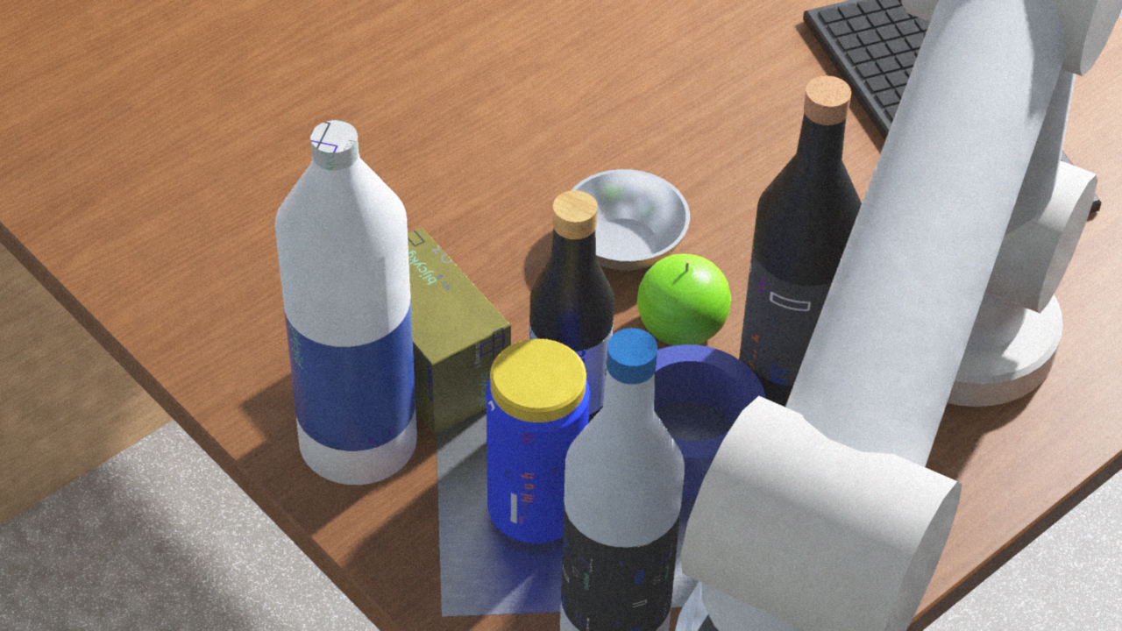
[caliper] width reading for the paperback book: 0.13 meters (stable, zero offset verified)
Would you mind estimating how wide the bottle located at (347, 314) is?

0.09 meters.

